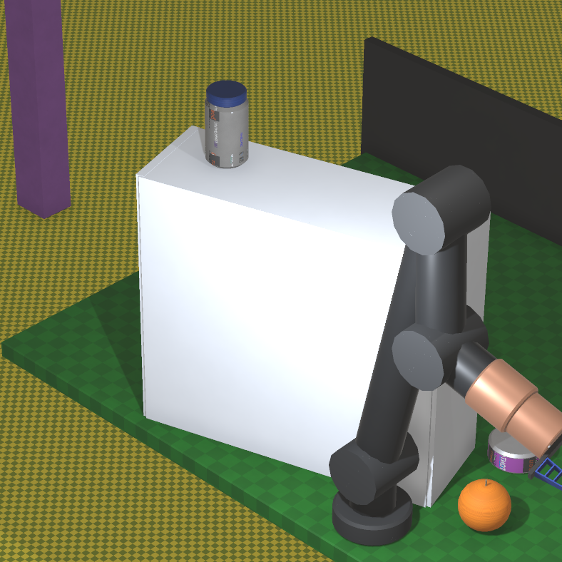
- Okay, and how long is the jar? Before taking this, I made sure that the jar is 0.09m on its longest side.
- 0.09m.
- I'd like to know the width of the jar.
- 0.04m.
